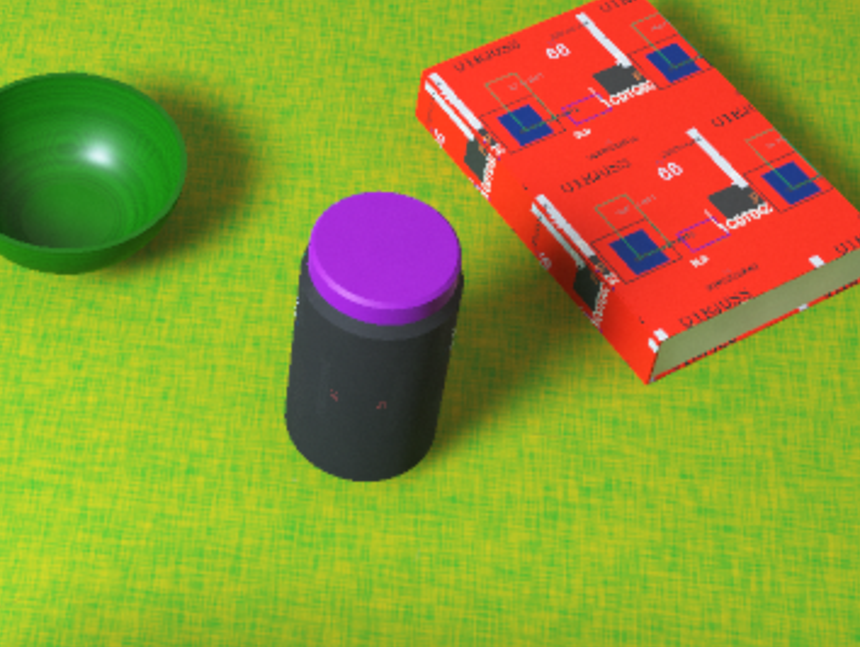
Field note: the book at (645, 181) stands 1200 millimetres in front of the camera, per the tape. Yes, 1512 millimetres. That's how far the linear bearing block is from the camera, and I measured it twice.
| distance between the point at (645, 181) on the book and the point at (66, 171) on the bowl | 310 millimetres |
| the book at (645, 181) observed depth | 1200 millimetres |
